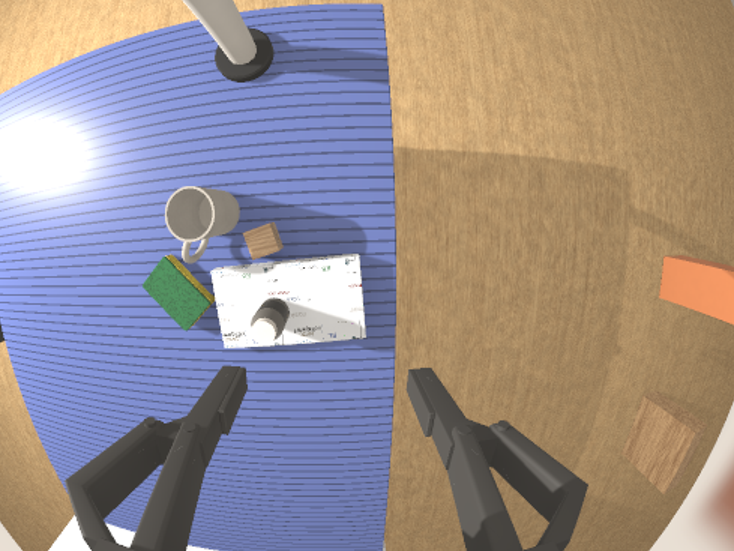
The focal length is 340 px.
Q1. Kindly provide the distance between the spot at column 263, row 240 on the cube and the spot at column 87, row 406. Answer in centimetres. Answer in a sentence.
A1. A straight line from the spot at column 263, row 240 on the cube to the spot at column 87, row 406 would be 55.1 cm long.

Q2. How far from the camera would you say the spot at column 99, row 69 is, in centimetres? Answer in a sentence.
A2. The distance between the lens and the spot at column 99, row 69 is 38.8 cm.

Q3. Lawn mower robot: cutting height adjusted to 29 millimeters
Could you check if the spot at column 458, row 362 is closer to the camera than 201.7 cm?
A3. Yes

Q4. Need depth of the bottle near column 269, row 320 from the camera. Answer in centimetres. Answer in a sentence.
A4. The depth at the bottle near column 269, row 320 is 39.4 cm.

